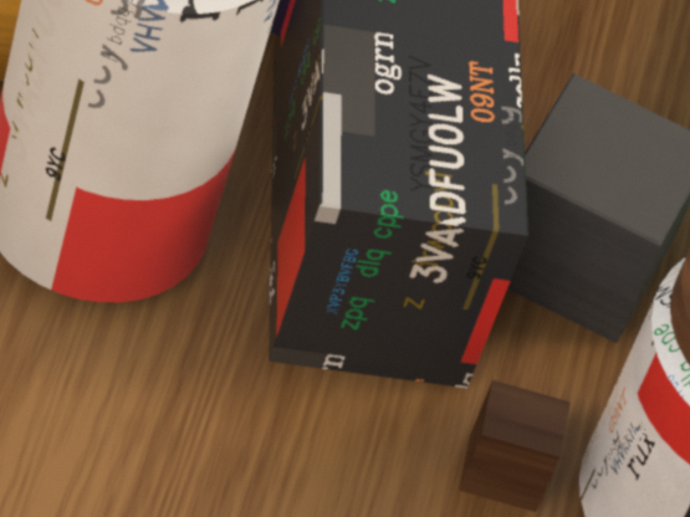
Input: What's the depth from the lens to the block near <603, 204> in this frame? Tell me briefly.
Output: Around 105.4 cm.
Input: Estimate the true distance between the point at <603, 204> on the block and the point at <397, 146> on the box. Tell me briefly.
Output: approx 7.3 cm
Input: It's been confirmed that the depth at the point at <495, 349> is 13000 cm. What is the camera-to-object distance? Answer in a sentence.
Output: About 107.4 cm, going by the photo. Is 13000 cm a typo?
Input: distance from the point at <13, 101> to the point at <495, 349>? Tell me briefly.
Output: About 16.8 cm, straight-line.
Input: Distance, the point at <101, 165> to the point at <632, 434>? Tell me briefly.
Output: Roughly 16.6 cm.
